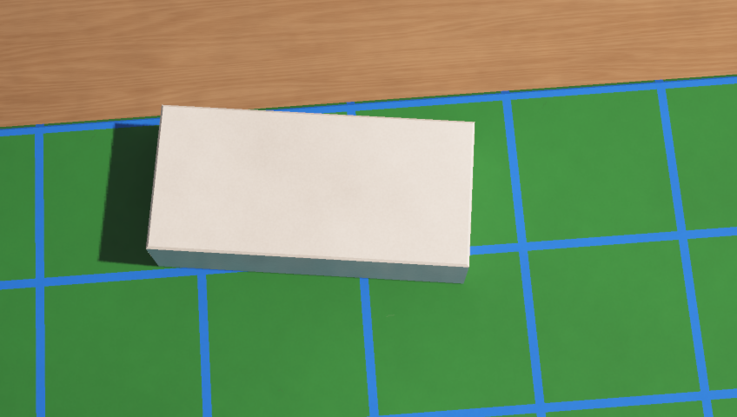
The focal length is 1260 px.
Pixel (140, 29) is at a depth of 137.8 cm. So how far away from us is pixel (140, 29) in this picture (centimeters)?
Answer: Depth: 137.8 cm.
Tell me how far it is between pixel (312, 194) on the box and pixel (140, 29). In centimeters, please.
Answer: It comes to 100 cm.
